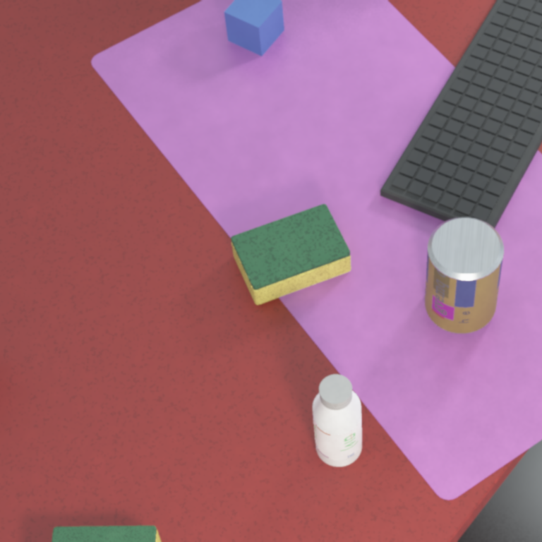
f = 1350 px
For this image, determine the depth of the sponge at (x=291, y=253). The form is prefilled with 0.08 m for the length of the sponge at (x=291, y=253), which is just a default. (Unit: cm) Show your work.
True size ≈ 11.2 cm
Endpoints: (241, 271), (341, 235)
Apparent size = √((341 - 241)² + (271 - 235)²) = 106 px
Depth = focal length × true size / apparent size = 1350 × 11.2 / 106 = 142.6 cm
